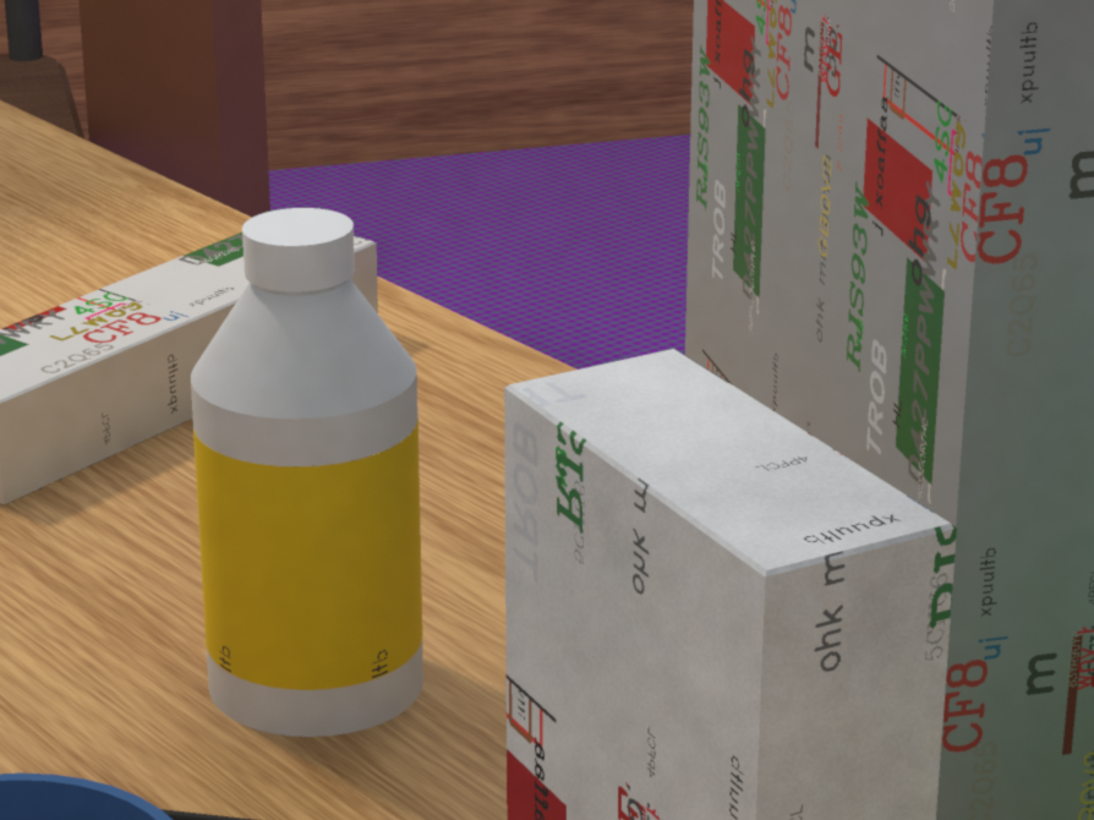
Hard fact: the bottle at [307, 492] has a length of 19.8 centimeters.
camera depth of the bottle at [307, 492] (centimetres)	98.9
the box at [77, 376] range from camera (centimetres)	123.8
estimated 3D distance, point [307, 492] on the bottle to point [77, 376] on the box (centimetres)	27.5
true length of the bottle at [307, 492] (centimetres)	19.8
